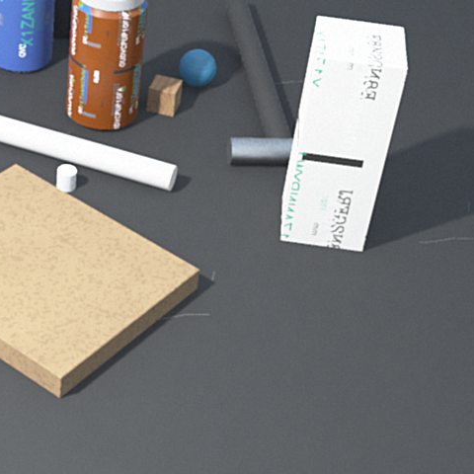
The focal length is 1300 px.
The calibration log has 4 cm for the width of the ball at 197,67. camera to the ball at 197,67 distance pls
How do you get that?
Actual span = 4.0 cm (from the question)
Edges: (184, 55), (209, 80)
Span in the image = sqrt((209 - 184)^2 + (80 - 55)^2) = 35 px
Distance from the camera = focal length * actual span / span in the image = 1300 * 4.0 / 35 = 148.6 cm
